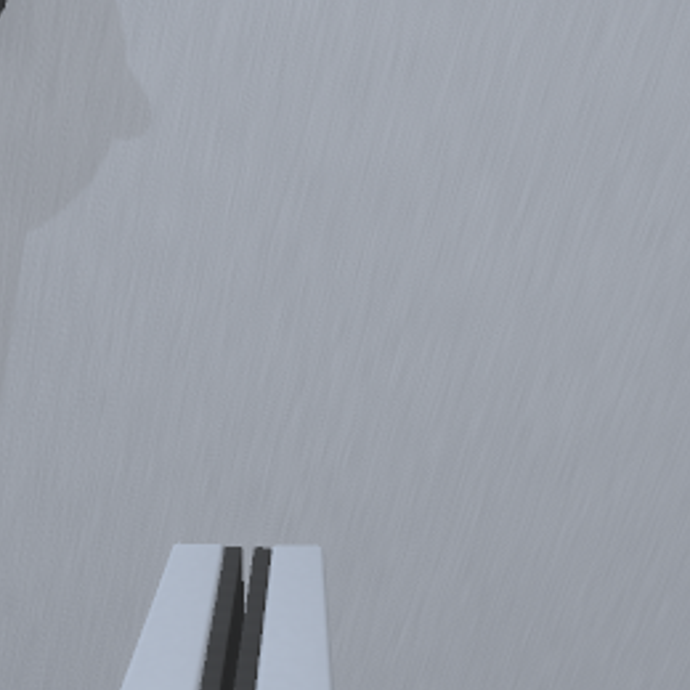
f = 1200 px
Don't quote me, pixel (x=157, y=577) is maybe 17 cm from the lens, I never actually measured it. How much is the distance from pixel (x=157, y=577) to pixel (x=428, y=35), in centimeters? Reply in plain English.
Around 16 cm, point to point.

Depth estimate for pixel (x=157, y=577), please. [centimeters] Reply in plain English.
About 32 cm.

